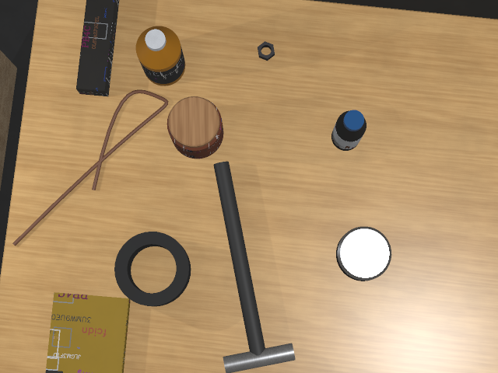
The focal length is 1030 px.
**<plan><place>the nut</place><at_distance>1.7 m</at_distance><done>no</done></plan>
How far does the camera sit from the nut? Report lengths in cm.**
About 168 cm.

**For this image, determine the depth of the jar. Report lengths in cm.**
About 156 cm.

